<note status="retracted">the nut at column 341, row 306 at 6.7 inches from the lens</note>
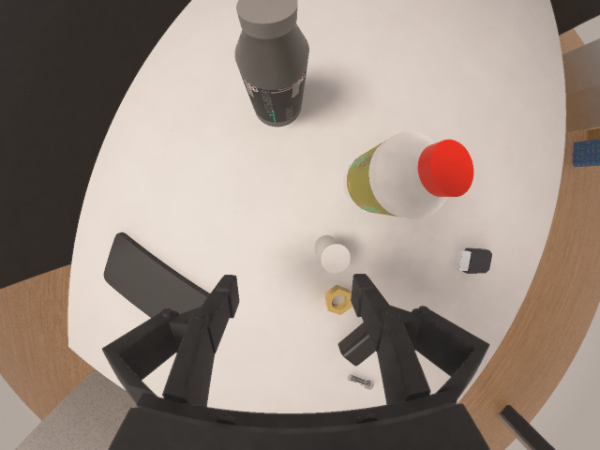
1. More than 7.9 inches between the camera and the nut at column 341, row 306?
yes
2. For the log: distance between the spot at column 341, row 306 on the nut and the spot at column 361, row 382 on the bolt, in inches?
4.5 inches
